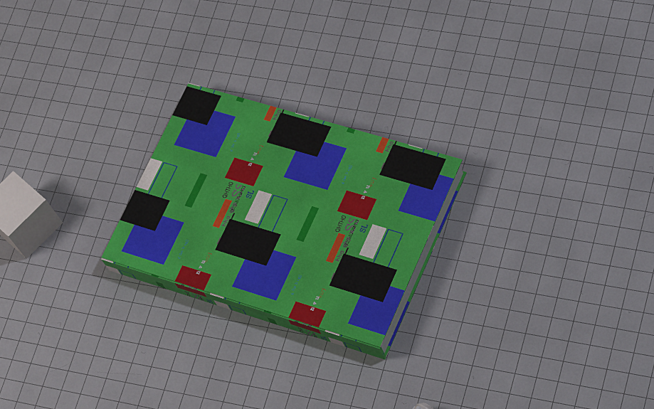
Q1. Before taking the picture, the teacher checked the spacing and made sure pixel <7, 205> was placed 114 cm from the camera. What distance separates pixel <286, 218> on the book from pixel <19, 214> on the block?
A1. 15 cm

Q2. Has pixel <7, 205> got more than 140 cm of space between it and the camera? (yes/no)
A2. no

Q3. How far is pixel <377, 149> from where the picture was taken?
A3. 112 cm

